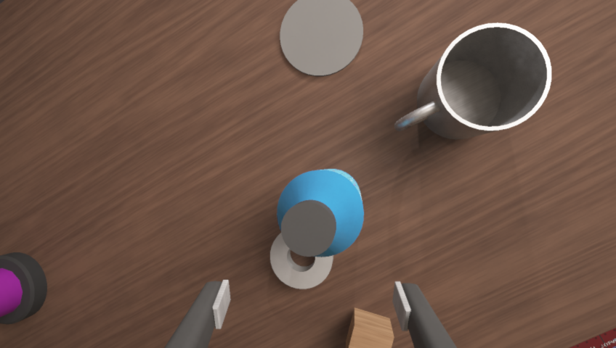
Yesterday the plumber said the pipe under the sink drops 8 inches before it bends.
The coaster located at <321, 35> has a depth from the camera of 14.2 inches.
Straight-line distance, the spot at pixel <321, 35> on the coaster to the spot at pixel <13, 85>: 16.3 inches.
